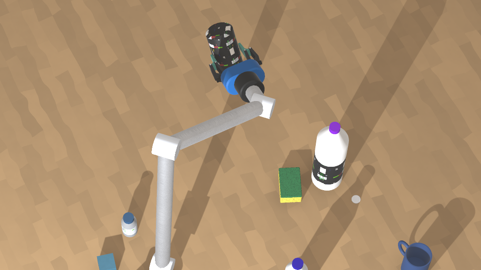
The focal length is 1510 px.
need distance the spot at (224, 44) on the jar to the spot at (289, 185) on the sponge 0.49 m
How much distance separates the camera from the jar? 4.01 m
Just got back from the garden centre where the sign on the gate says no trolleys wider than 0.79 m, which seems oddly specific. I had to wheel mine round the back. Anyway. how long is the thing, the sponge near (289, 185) 0.1 m
